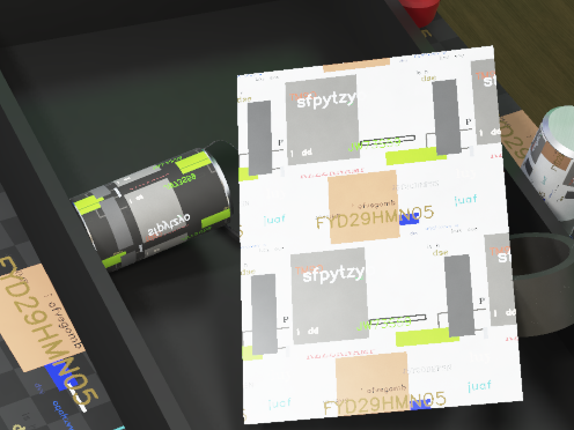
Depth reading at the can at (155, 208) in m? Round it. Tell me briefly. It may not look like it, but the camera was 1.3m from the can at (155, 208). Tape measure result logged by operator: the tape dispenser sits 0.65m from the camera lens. Depth: 1.3m.
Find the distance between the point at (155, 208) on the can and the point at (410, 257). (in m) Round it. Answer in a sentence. It comes to 0.2m.
